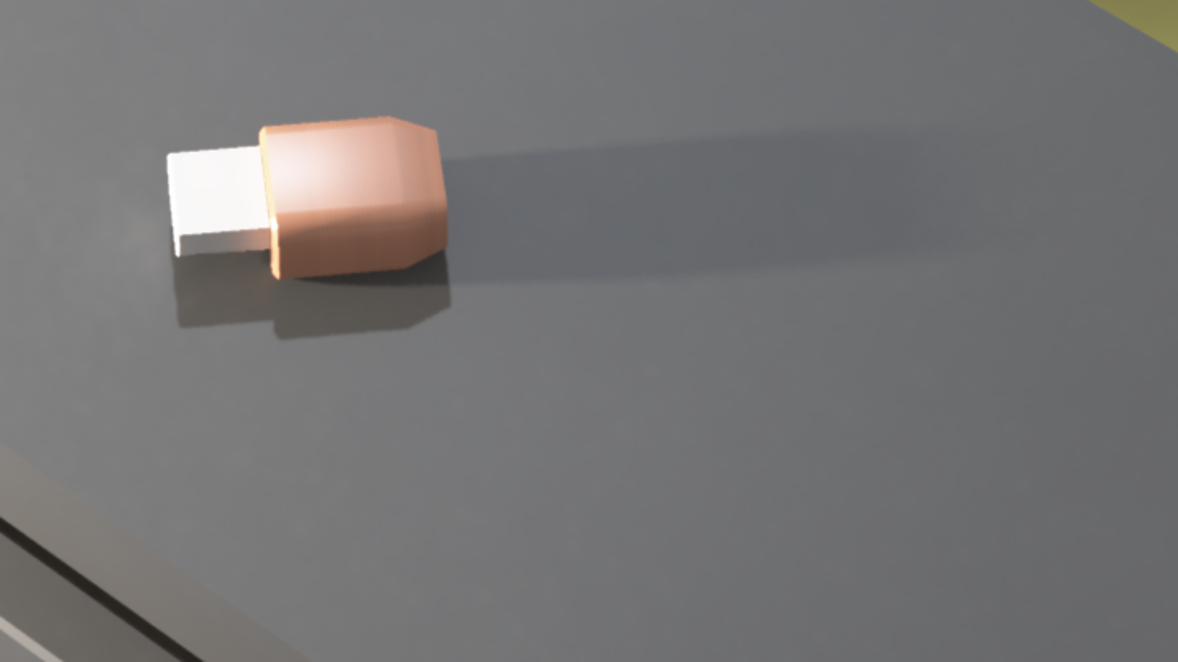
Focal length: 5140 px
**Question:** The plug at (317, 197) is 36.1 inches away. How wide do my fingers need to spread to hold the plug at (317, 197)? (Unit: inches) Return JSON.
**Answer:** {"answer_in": 1.1}

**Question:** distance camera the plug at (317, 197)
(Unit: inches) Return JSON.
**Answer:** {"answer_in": 36.1}

